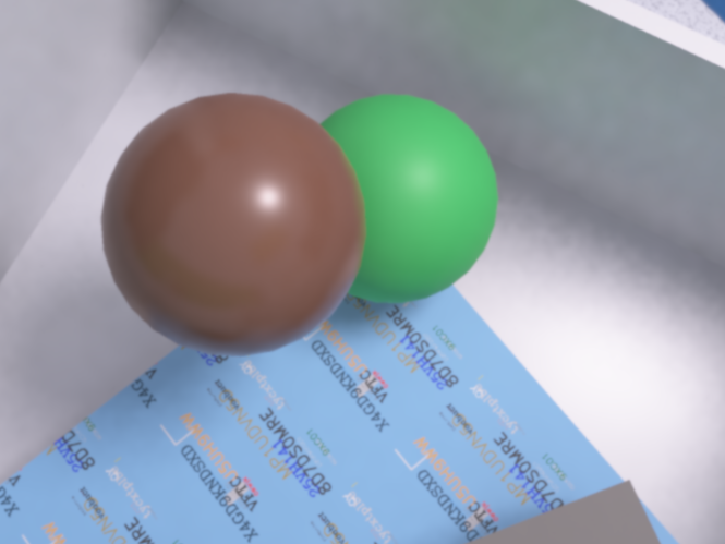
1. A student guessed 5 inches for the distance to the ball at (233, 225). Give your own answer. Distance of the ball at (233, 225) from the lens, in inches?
Roughly 8.1 inches from the viewpoint.
